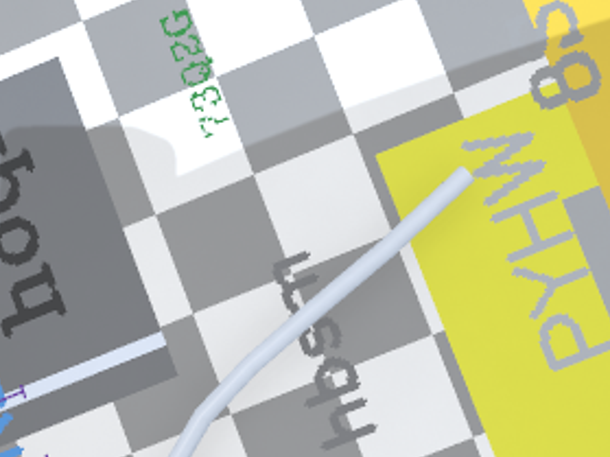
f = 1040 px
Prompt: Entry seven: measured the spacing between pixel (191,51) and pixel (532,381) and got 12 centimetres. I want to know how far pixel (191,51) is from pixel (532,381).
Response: 12 centimetres

